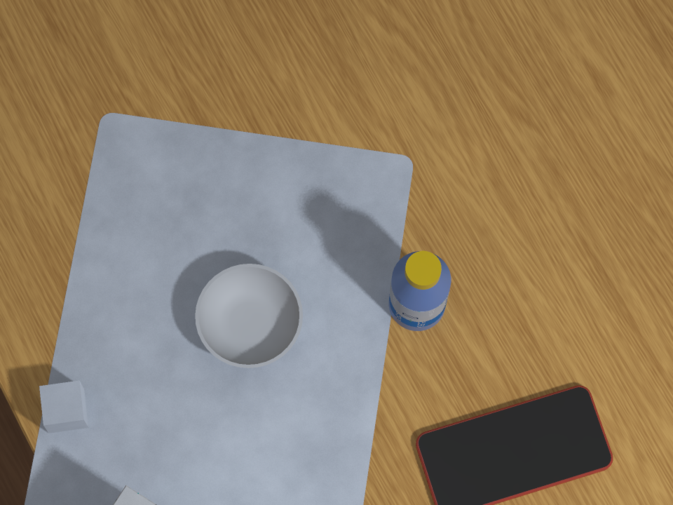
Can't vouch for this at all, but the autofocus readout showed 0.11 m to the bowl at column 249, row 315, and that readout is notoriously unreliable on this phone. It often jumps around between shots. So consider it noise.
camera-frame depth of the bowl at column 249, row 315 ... 1.75 m
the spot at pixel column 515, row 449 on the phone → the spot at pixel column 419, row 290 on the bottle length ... 0.17 m
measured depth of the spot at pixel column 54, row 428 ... 1.71 m
